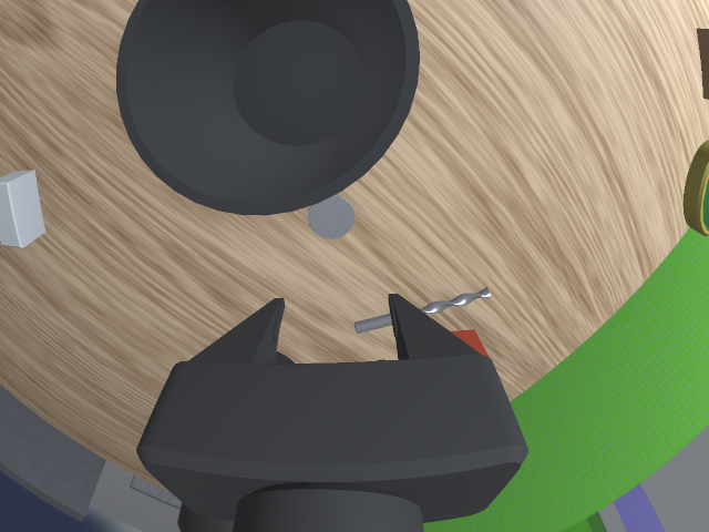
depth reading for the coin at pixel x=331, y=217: 177 mm
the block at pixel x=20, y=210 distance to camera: 134 mm
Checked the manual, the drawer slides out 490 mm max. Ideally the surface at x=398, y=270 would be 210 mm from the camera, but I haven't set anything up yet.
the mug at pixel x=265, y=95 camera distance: 142 mm
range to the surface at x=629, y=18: 120 mm
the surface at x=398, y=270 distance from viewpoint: 198 mm
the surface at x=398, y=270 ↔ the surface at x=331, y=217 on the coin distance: 53 mm
